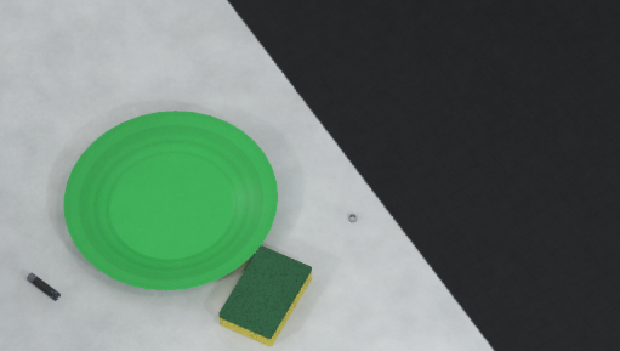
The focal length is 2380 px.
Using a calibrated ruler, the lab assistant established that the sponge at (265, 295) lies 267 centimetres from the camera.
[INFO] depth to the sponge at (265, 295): 267 centimetres
